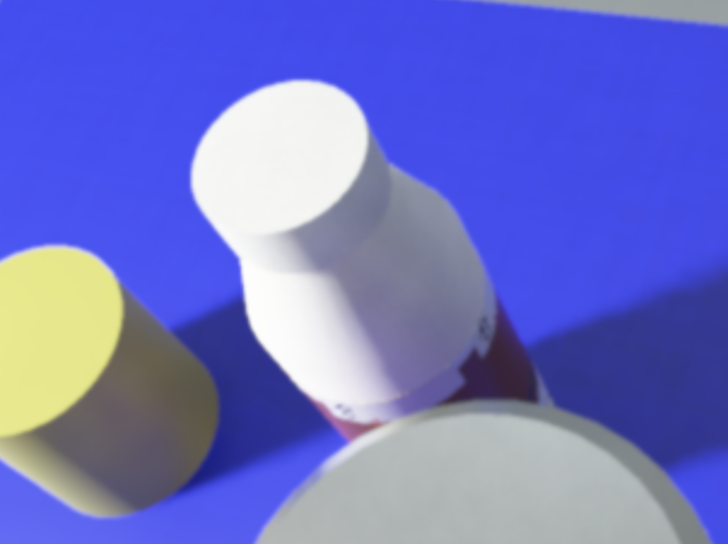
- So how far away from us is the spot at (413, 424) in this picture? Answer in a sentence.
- The depth of the spot at (413, 424) is 19 cm.
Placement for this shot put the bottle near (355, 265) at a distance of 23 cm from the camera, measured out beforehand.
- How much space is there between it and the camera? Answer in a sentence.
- The camera is separated from the bottle near (355, 265) by 23 cm.
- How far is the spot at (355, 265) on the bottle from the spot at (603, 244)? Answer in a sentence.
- Going straight from the spot at (355, 265) on the bottle to the spot at (603, 244) covers 13 cm.
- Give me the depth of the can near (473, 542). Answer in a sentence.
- The can near (473, 542) has a depth from the camera of 19 cm.
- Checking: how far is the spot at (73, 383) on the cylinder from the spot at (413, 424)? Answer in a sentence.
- The straight-line distance between the spot at (73, 383) on the cylinder and the spot at (413, 424) is 13 cm.
